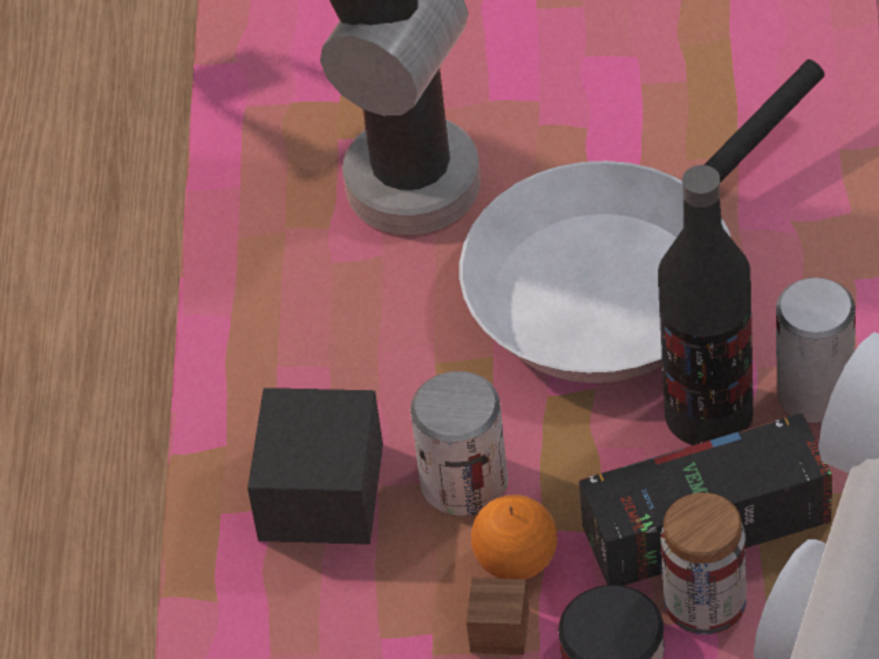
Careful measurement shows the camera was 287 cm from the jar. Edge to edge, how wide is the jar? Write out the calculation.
Depth = 287.0 cm (your figure)
Endpoints: (663, 564), (745, 562)
Apparent span = √((745 − 663)² + (564 − 562)²) = 82 px
Focal length ≈ 3680 px
Real span = depth × apparent span / focal length = 287.0 × 82 / 3680 = 6.4 cm
